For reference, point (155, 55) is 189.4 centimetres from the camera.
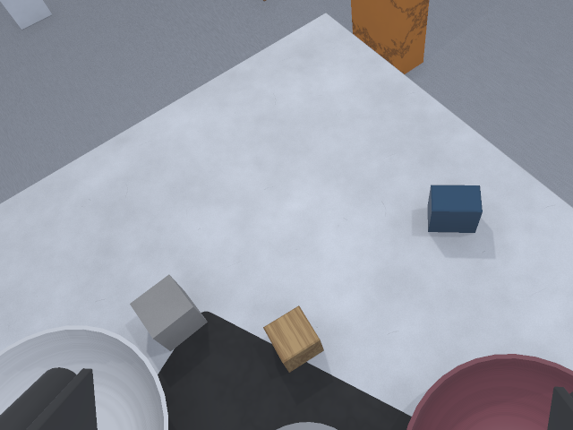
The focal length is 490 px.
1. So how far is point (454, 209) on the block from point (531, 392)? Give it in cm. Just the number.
14
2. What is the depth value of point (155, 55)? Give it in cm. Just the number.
189.4
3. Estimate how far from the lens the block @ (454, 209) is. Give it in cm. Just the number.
37.7
